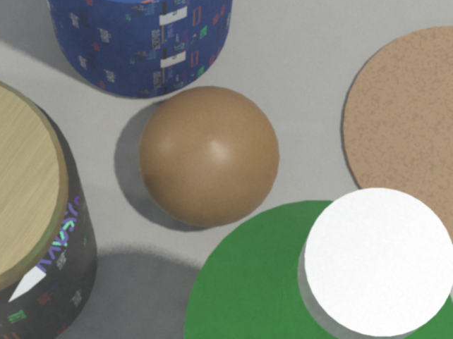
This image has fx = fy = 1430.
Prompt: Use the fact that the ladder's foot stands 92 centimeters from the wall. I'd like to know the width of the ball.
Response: I'd estimate 5.5 centimeters.

